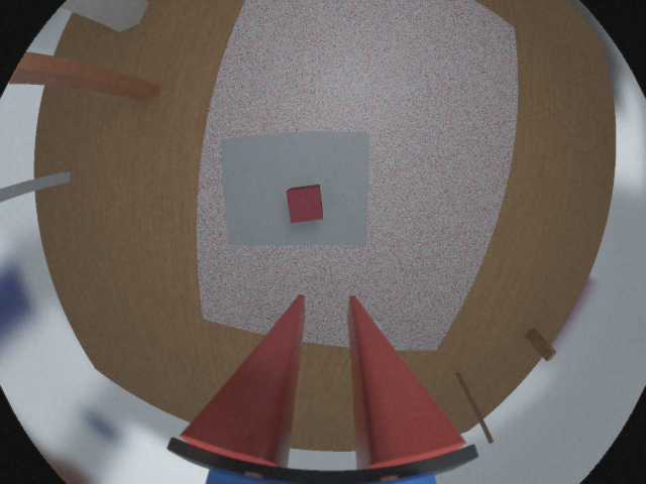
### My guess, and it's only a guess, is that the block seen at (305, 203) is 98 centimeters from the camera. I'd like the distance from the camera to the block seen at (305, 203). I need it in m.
Along the camera's viewing axis, the block seen at (305, 203) is 0.406 metres out.

